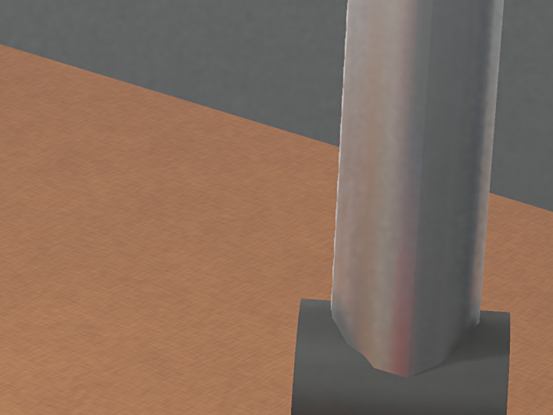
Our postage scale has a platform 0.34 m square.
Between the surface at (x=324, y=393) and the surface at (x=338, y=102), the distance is 3.47 m.
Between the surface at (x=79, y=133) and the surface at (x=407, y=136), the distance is 0.76 m.
